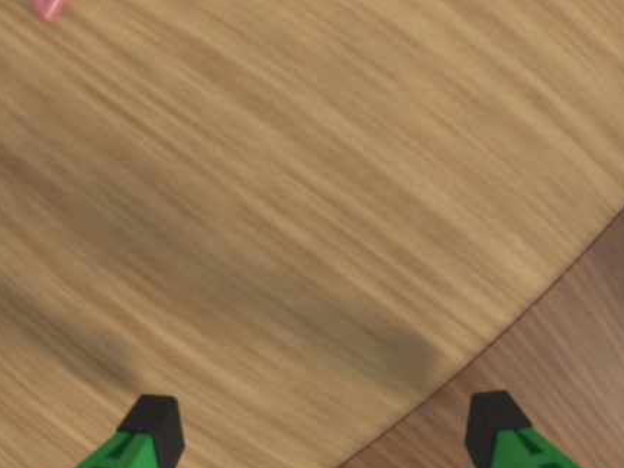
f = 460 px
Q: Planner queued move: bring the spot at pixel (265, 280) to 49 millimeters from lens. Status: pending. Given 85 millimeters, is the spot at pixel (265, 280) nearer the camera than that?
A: nope
